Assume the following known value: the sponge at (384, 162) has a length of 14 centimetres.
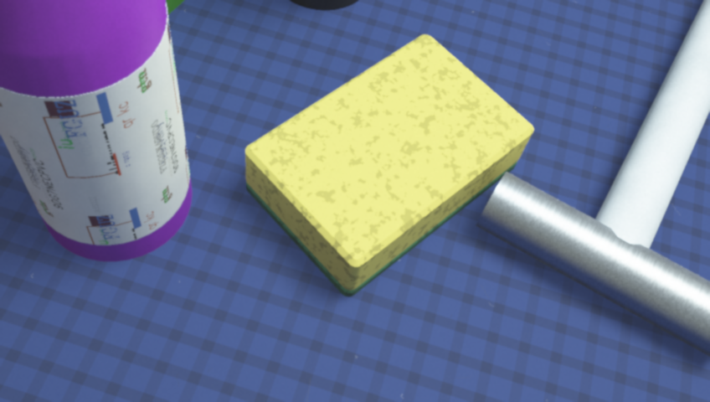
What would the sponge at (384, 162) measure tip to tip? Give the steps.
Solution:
Real size = 14.0 cm (given)
So the length is 14.0 cm.
